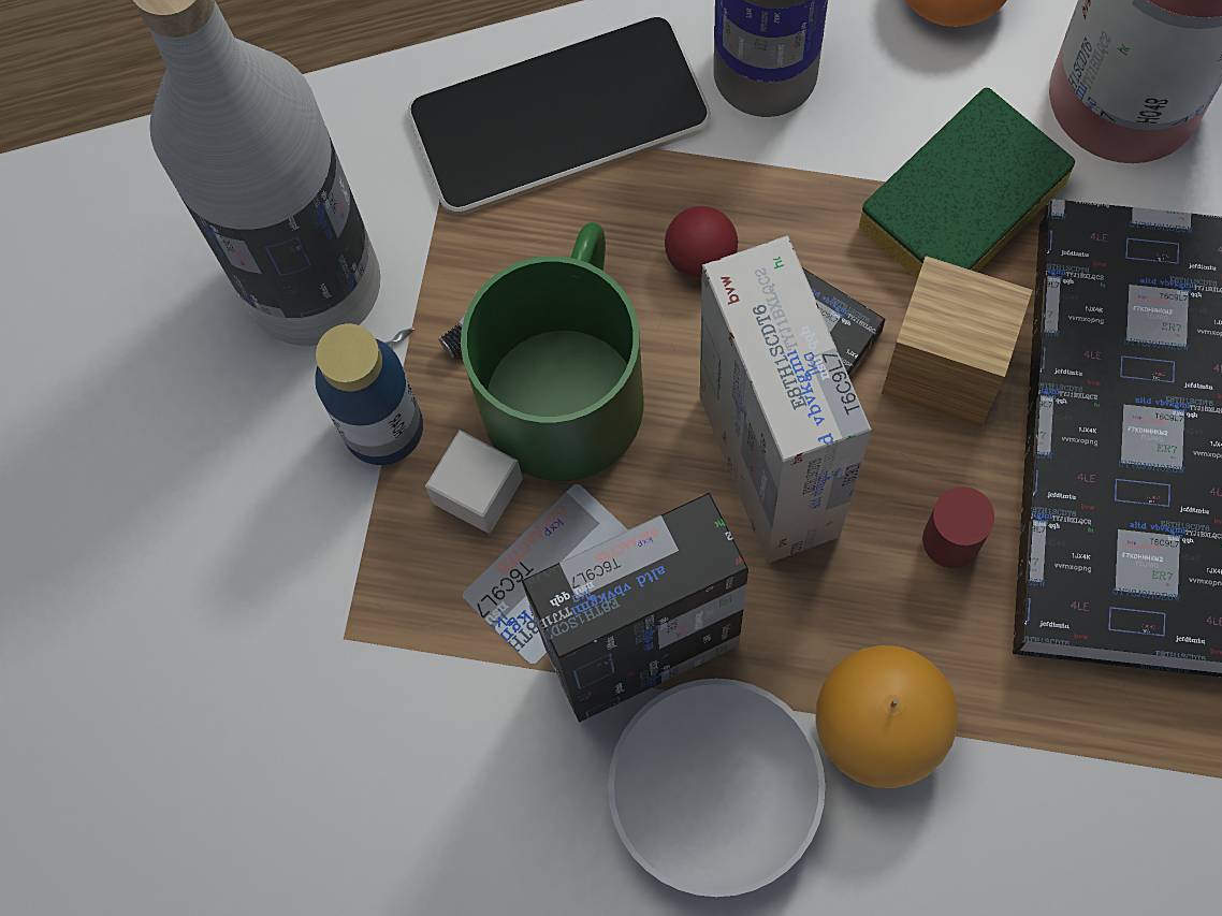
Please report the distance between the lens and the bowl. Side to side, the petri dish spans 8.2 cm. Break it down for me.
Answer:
Actual span ≈ 10.6 cm
Edge pixels: (640, 711), (793, 864)
Span in pixels = √((793 − 640)² + (864 − 711)²) = 216 px
Focal length ≈ 1870 px
Depth = focal length × actual span ÷ span in pixels = 1870 × 10.6 ÷ 216 = 91.8 cm
